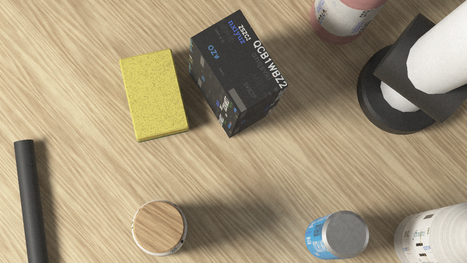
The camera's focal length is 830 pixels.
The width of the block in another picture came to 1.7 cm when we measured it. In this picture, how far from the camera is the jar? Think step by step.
Actual size ≈ 6.1 cm
Opposite edges: (133, 219), (185, 236)
Size in pixels = sqrt((185 - 133)^2 + (236 - 219)^2) = 55 px
Depth = focal length * actual size / size in pixels = 830 * 6.1 / 55 = 92.1 cm
